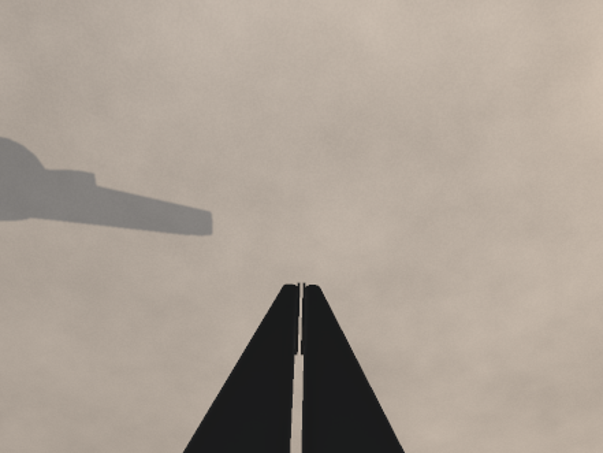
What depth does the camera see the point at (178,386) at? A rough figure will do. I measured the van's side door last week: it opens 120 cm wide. 23 cm
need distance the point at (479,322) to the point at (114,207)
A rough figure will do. 16 cm
